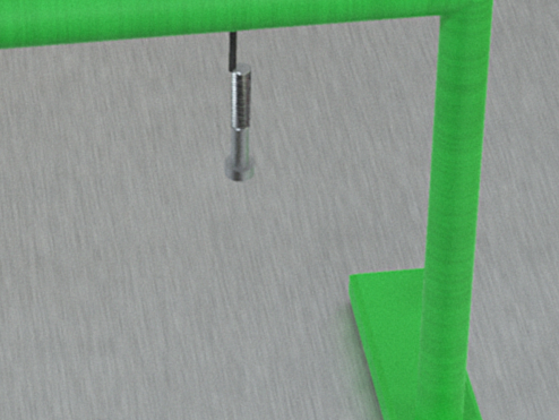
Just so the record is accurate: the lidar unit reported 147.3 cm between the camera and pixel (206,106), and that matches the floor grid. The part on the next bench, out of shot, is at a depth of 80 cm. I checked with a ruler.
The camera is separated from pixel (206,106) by 147.3 cm.
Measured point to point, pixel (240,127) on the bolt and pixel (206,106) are 28.9 cm apart.
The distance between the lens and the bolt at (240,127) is 118.5 cm.
